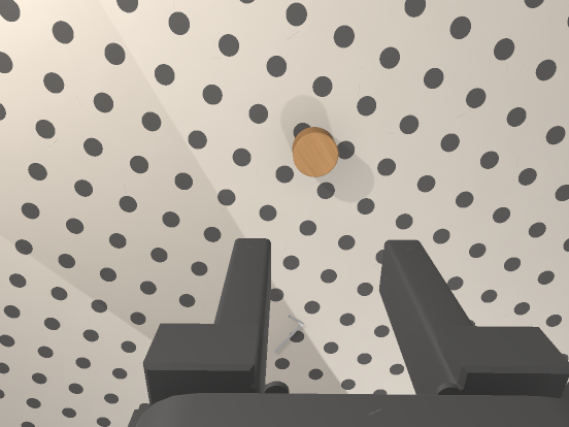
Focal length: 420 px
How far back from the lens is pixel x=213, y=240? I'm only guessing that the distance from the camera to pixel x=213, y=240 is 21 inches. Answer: 17.9 inches
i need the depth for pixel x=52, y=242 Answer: 17.9 inches
